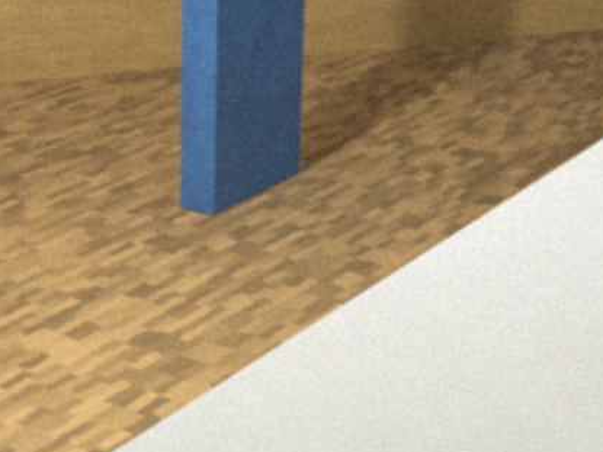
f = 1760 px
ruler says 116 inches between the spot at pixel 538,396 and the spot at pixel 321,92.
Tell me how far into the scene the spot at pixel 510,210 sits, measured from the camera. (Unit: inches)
51.3
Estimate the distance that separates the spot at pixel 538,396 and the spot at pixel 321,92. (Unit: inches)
116
